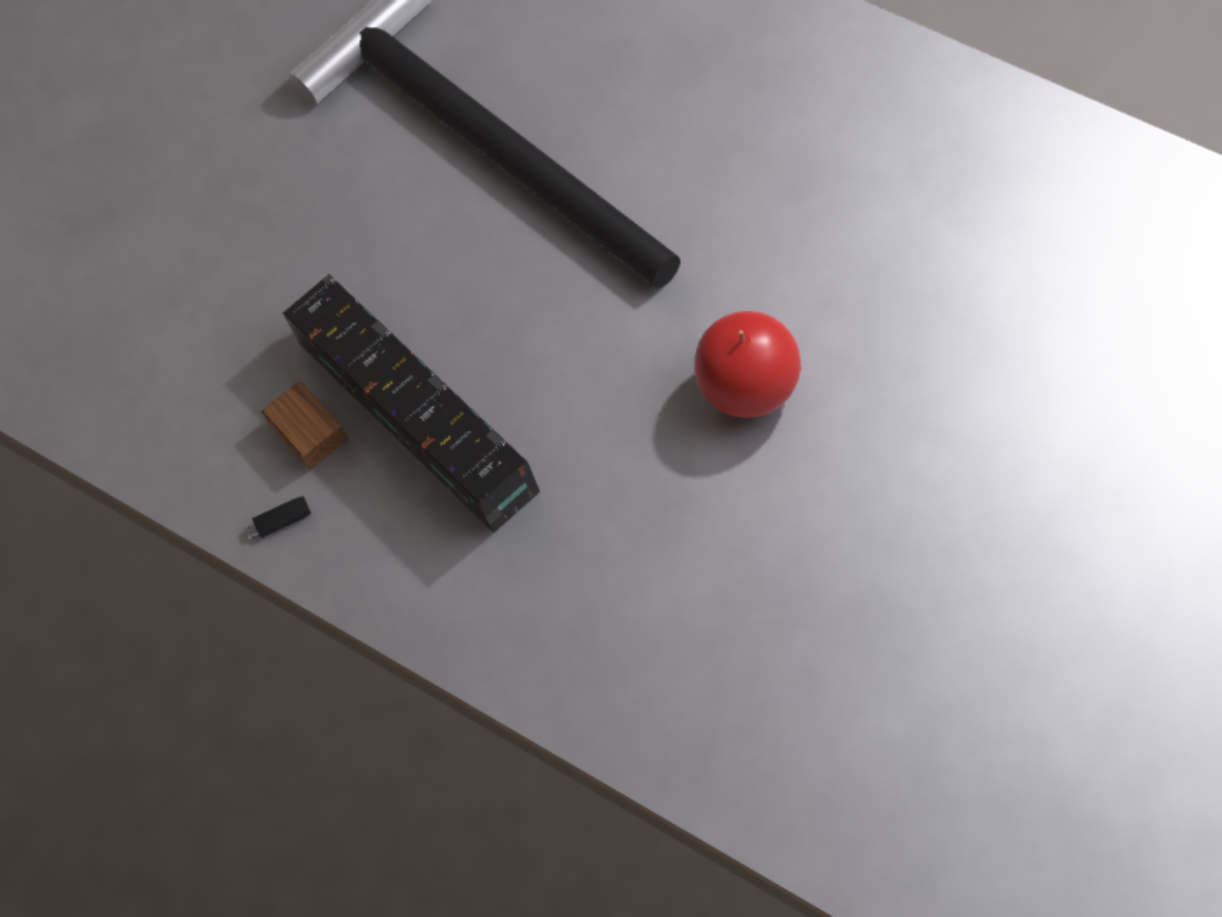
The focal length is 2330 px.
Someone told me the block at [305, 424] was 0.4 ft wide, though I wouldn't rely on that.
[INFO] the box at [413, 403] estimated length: 0.6 ft
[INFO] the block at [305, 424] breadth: 0.1 ft
